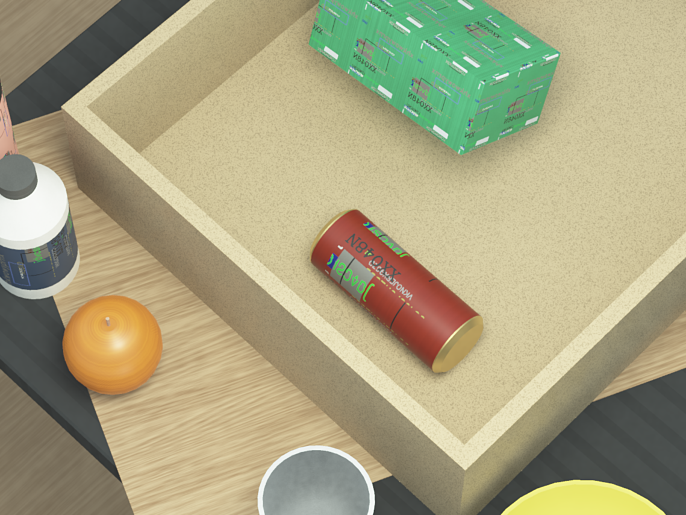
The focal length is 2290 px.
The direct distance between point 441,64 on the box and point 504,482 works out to 1 ft.
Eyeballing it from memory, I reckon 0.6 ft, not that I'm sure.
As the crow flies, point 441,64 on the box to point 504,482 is 1 ft.
